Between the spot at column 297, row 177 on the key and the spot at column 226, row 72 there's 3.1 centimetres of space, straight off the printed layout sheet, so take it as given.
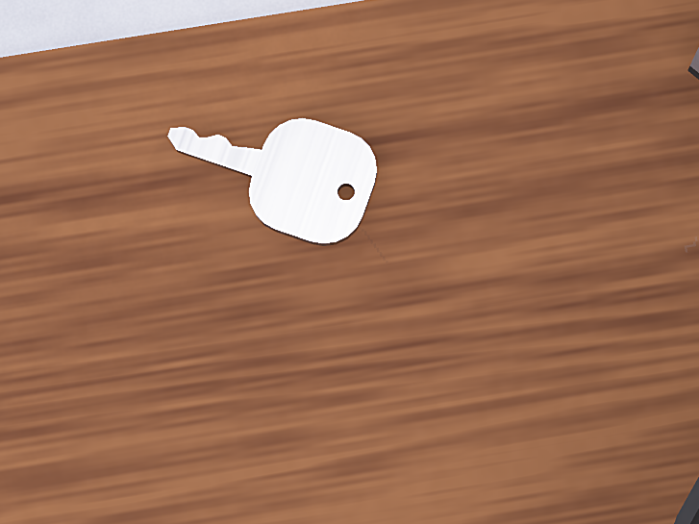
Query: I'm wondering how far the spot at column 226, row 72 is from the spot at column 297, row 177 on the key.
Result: From what you told me, 3.1 centimetres.
